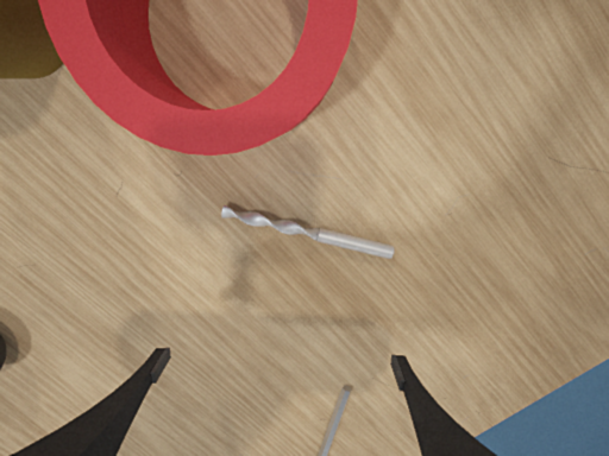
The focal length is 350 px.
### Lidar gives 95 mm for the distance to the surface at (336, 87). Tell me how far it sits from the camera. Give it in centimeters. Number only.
9.5

